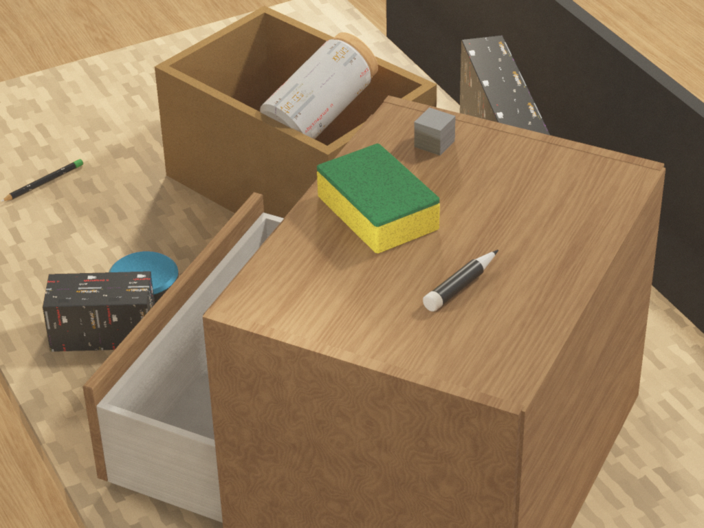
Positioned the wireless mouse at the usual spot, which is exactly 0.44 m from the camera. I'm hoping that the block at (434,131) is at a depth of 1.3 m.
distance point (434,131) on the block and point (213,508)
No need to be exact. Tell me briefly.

Approximately 0.4 m.

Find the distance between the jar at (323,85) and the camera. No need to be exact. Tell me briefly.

Around 2 m.

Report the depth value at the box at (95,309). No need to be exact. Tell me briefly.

The depth is 1.9 m.

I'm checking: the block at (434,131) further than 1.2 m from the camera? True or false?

true

